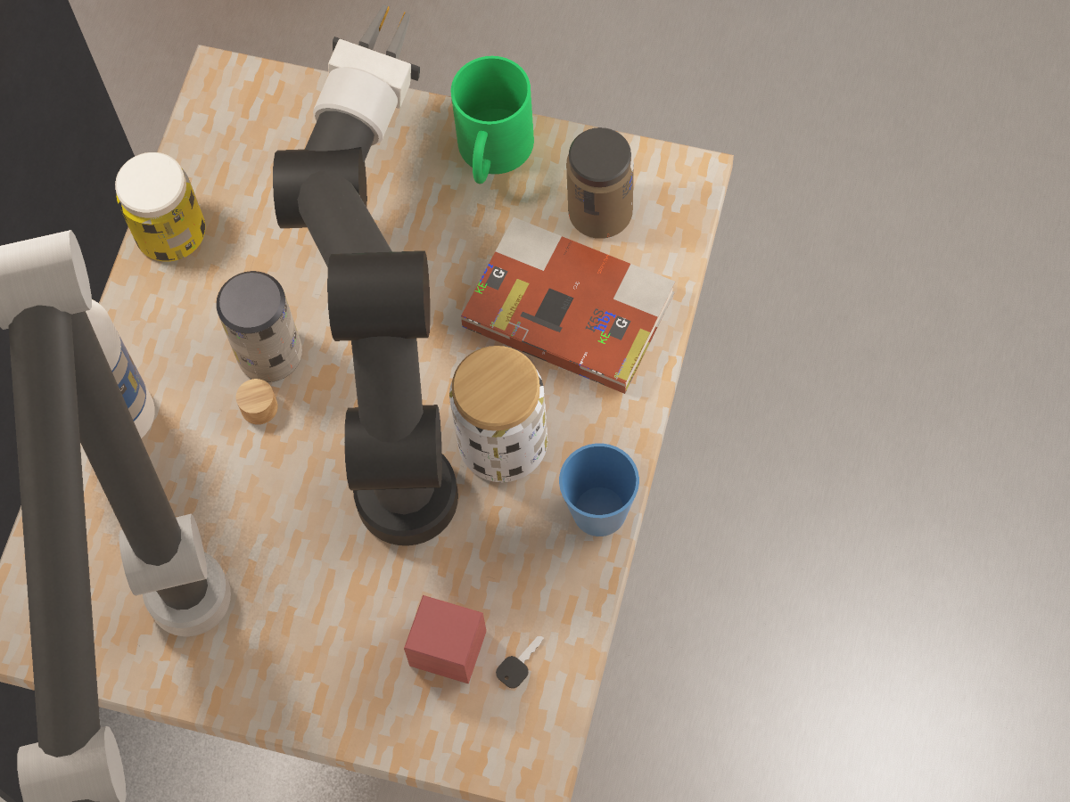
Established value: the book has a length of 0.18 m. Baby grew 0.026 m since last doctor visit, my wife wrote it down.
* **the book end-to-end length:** 0.18 m
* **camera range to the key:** 1.86 m
